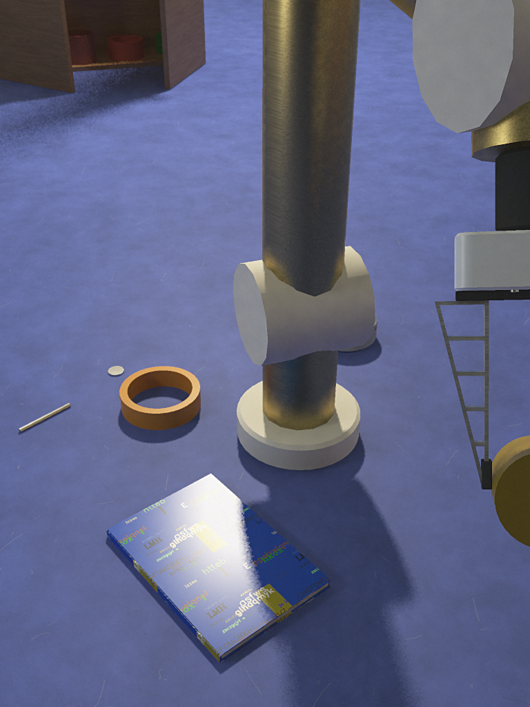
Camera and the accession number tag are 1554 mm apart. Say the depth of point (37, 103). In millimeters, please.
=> 1954 mm
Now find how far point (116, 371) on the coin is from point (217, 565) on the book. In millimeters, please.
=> 352 mm
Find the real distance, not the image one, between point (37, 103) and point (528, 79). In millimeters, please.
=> 1737 mm
